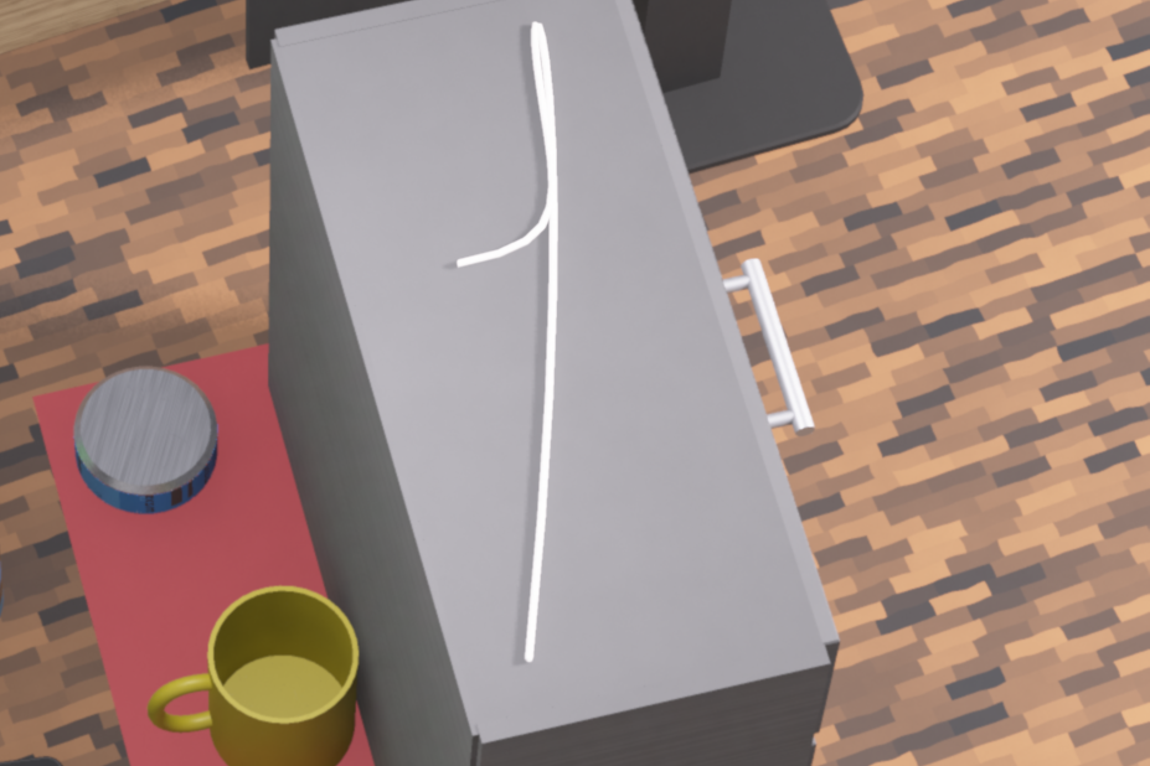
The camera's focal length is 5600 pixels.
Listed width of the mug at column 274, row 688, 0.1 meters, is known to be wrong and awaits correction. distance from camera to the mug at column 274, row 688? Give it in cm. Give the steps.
Real size ~ 9.7 cm
Edge pixels: (208, 643), (354, 728)
Size in pixels = sqrt((354 - 208)**2 + (728 - 643)**2) = 169 px
Distance = focal length * real size / size in pixels = 5600 * 9.7 / 169 = 321.4 cm
